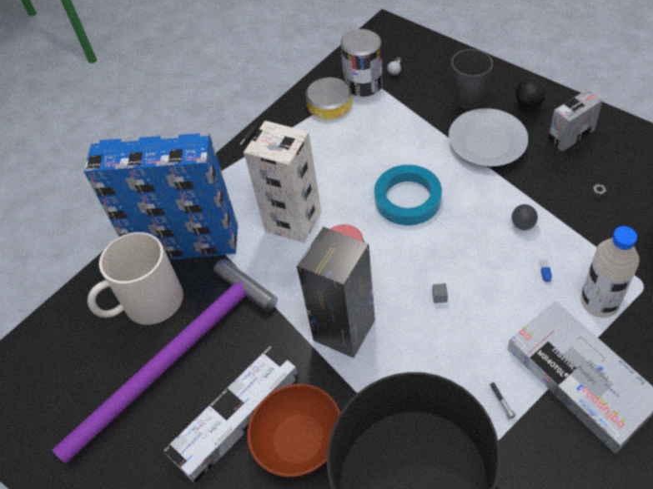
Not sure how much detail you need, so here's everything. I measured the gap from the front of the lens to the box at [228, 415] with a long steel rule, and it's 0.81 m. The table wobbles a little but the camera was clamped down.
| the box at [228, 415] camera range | 0.81 m |
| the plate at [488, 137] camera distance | 1.13 m |
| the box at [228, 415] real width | 0.05 m |
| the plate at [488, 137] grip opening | 0.12 m |
